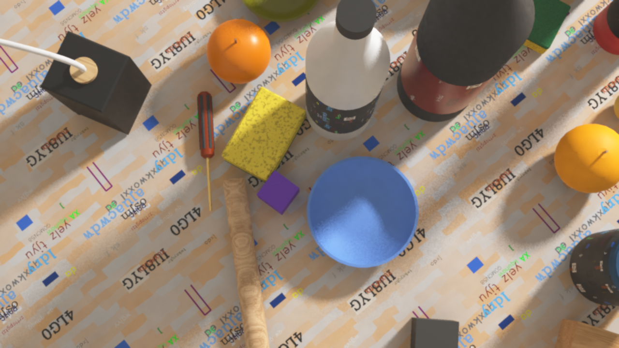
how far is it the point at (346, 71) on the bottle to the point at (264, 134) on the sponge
Roughly 8.2 in.
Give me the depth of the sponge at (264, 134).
Close to 32 in.
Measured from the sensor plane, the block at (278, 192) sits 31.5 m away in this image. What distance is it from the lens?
It looks closer to 31.5 in, so I'd double-check that 31.5 m.
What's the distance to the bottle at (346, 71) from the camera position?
That's 24.6 in.
